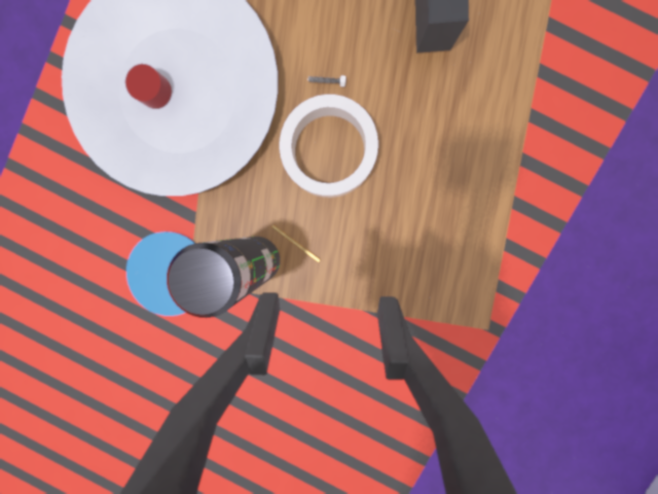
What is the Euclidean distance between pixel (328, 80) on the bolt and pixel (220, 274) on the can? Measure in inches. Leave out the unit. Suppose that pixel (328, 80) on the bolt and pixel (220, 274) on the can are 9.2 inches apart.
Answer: 9.2
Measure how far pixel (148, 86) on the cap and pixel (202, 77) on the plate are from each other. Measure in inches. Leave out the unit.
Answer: 2.1
